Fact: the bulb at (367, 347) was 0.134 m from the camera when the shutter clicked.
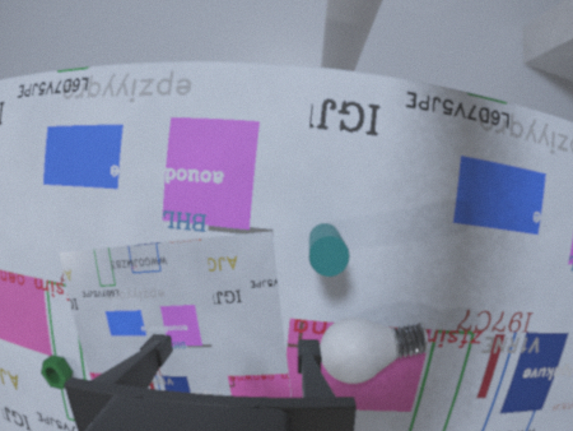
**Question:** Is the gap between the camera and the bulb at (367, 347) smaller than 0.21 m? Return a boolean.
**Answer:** true

